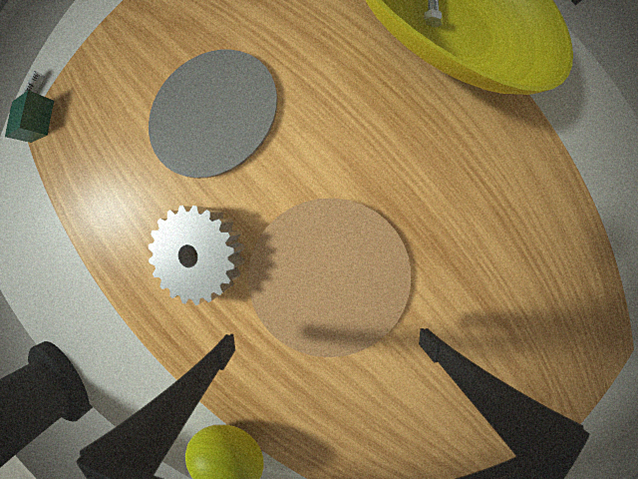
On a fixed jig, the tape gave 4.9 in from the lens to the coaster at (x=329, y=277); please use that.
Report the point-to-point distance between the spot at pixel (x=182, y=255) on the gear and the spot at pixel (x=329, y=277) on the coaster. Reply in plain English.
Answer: Straight-line distance, the spot at pixel (x=182, y=255) on the gear to the spot at pixel (x=329, y=277) on the coaster: 2.7 in.
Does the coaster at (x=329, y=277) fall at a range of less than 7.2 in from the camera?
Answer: Yep.
